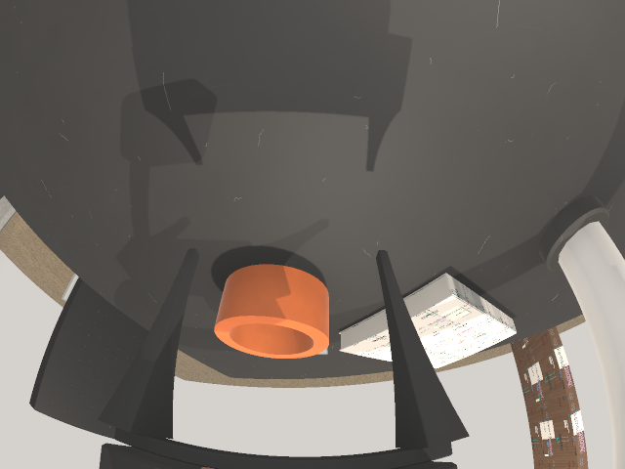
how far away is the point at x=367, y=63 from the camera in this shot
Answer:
10.5 centimeters
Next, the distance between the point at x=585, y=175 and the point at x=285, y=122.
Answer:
24.1 centimeters
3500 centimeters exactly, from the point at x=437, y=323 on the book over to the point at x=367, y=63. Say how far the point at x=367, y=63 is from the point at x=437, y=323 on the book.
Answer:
It looks closer to 24.9 centimeters, so I'd double-check that 3500 centimeters.
